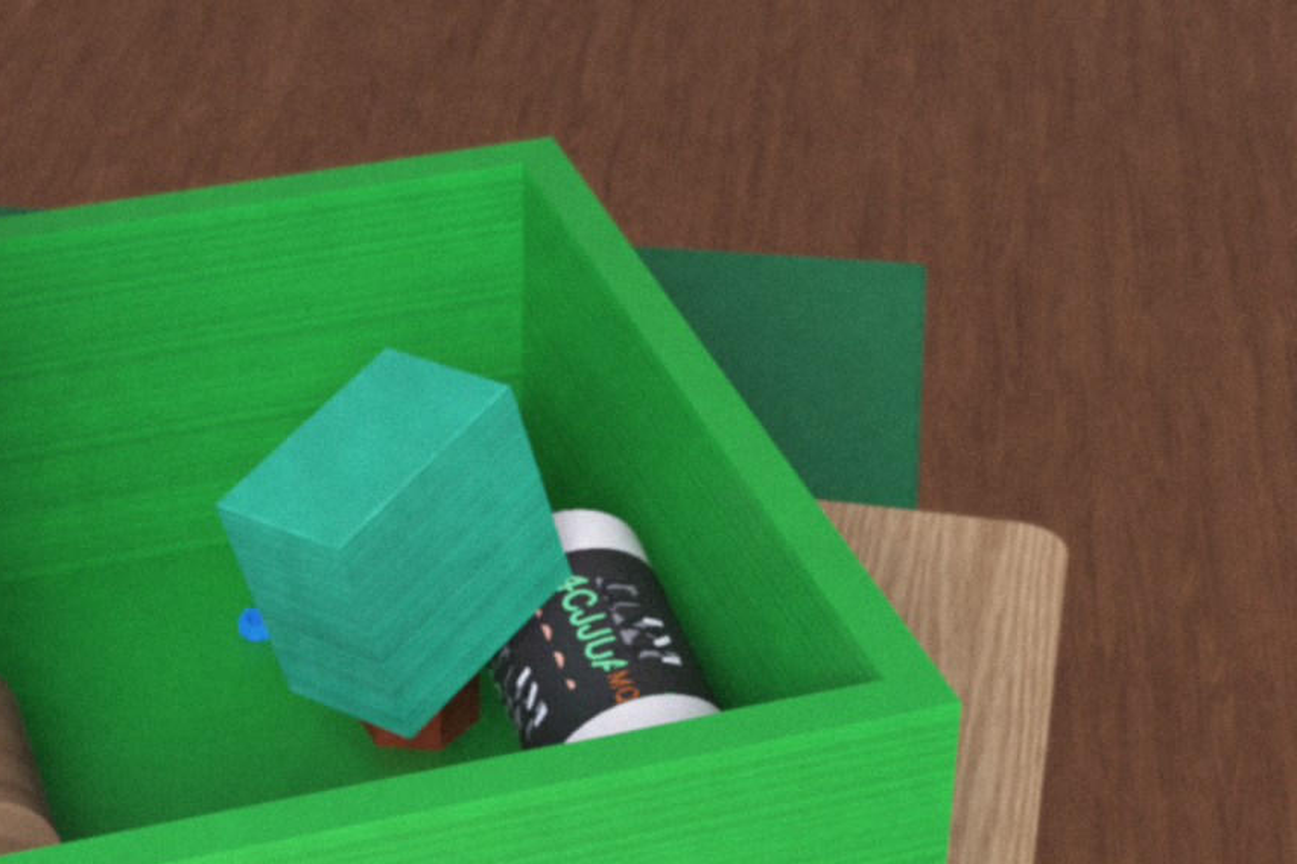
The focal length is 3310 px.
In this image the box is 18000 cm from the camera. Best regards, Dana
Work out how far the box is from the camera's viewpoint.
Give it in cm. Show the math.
18000 cm can't be right, so I'll go by the picture.
Real size ≈ 8.6 cm
Edge pixels: (277, 654), (523, 428)
Apparent size = √((523 − 277)² + (654 − 428)²) = 334 px
Distance from the camera = focal length × real size ÷ apparent size = 3310 × 8.6 ÷ 334 = 85.2 cm
